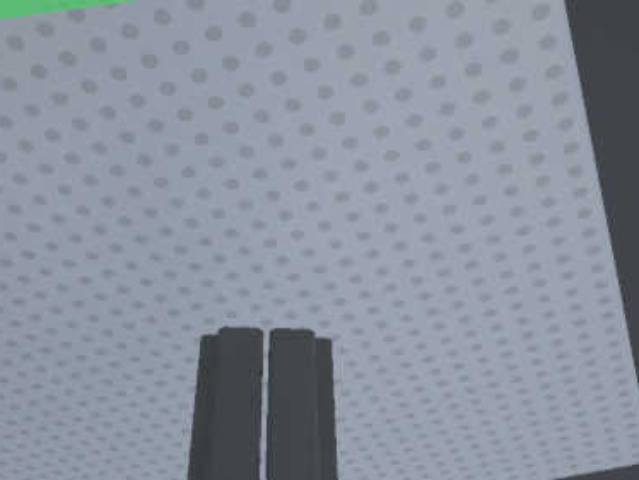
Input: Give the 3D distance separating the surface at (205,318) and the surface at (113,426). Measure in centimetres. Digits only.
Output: 14.9
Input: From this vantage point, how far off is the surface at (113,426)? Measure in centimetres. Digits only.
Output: 53.4
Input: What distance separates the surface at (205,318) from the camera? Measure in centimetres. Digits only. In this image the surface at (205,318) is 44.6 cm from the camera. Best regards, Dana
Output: 44.6
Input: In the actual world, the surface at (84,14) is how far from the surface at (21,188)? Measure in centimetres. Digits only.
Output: 10.9
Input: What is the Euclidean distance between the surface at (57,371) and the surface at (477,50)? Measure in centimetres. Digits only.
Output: 33.5
